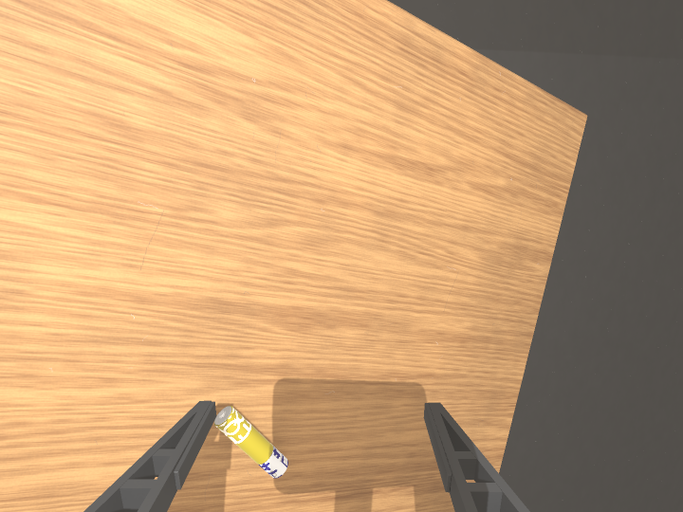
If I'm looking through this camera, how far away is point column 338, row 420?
20.5 centimetres

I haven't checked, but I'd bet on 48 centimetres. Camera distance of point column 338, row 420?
20.5 centimetres

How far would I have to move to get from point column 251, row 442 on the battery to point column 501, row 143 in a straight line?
21.5 centimetres

